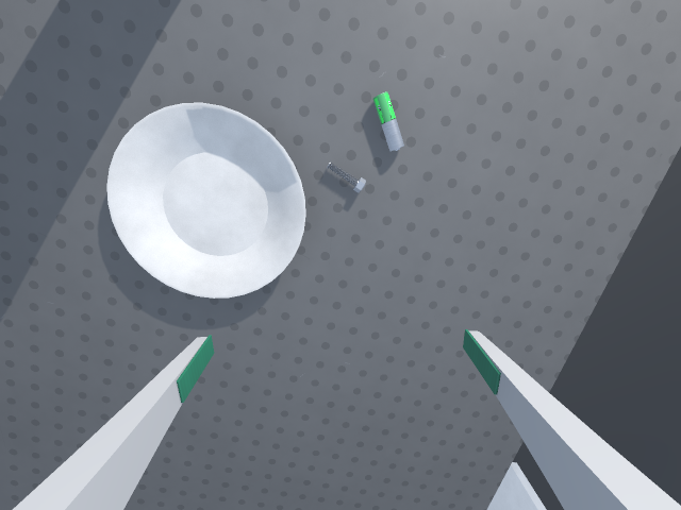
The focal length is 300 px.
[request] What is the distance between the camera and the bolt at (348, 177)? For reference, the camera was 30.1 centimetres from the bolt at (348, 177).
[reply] 30.1 centimetres
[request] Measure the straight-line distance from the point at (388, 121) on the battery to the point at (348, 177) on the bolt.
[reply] 6.4 centimetres
